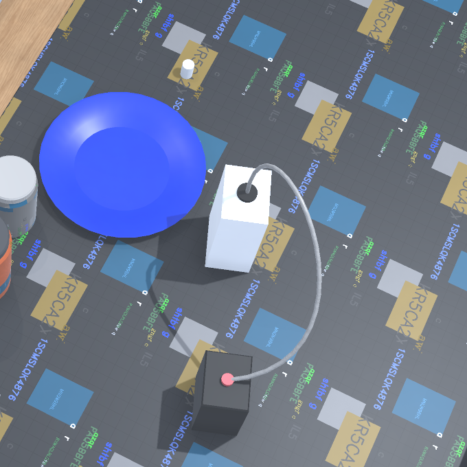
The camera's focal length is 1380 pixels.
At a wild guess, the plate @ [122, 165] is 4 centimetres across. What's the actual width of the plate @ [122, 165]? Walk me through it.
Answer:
Distance from the camera ~ 206.7 cm
Edge pixels: (39, 164), (205, 164)
Apparent size = 205 - 39 = 166 px
Physical size = distance from the camera * apparent size / focal length = 206.7 * 166 / 1380 = 24.9 cm
